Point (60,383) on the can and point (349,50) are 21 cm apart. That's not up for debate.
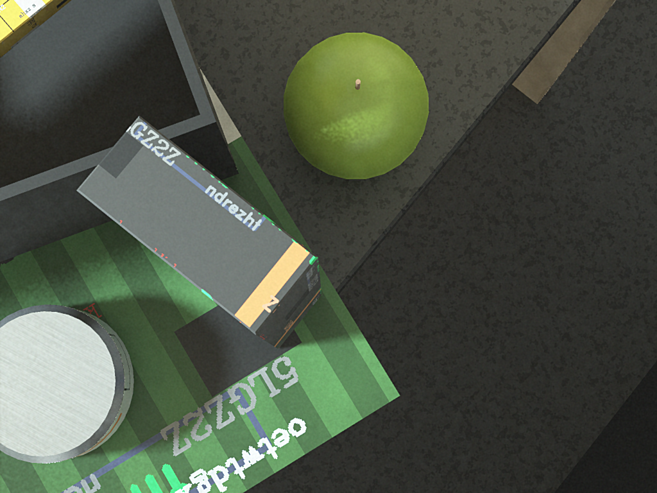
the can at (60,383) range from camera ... 48.8 cm
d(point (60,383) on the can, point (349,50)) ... 21 cm
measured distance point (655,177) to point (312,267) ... 87.3 cm
